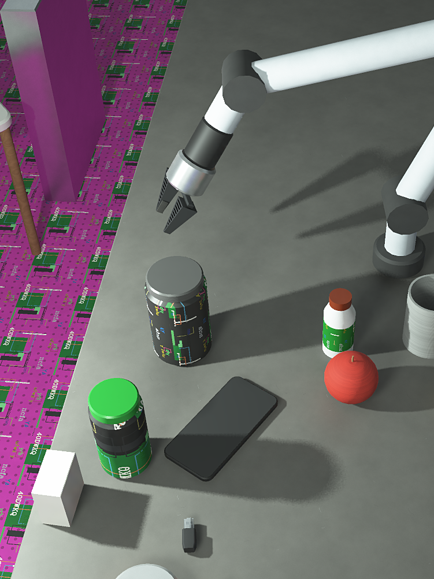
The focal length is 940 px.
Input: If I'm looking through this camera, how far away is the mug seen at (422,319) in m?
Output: Estimated at 1.248 m.
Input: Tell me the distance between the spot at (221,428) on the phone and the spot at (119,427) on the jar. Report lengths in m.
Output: Roughly 0.168 m in a straight line.
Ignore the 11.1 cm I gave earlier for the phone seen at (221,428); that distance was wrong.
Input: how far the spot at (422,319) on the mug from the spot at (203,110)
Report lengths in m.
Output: 0.688 m or so.
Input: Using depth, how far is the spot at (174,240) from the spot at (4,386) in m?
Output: Somewhere around 0.997 m.
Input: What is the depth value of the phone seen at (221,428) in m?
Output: Its depth is about 1.222 m.
